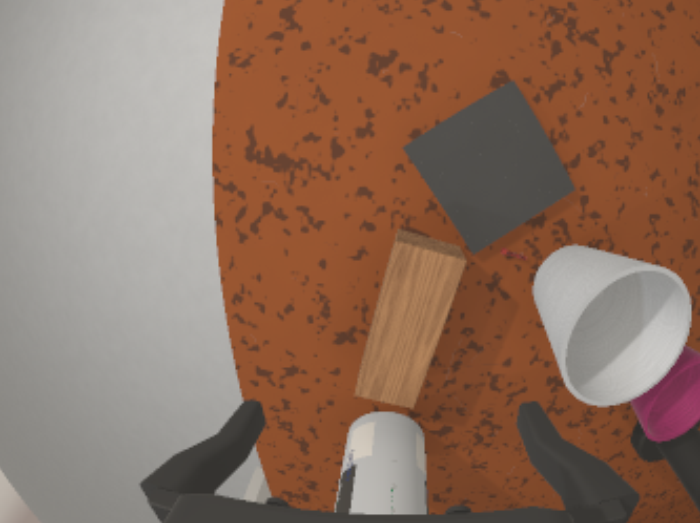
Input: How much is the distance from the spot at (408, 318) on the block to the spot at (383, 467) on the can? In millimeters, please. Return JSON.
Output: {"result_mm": 107}
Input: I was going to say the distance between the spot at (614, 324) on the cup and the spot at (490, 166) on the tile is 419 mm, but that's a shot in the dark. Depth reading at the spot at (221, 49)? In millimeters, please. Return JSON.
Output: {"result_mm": 219}
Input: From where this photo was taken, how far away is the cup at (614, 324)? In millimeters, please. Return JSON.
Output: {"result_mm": 200}
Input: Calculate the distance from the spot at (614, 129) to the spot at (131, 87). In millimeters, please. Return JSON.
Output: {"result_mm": 1241}
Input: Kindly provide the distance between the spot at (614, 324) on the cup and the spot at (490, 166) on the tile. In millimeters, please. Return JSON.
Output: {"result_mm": 140}
